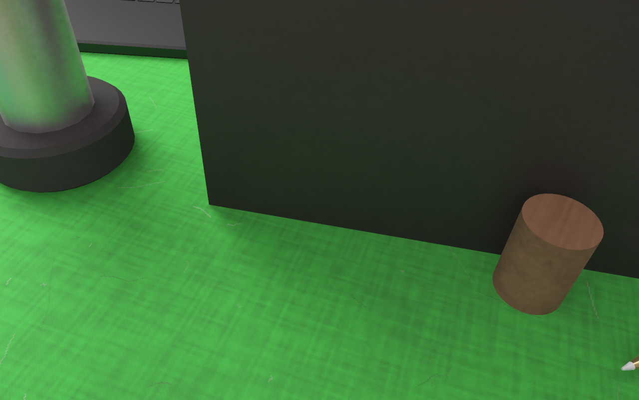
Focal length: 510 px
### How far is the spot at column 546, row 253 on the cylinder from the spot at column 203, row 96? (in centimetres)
Approx. 19cm.

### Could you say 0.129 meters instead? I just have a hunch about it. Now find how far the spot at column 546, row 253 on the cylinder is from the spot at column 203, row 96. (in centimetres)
Approx. 19cm.

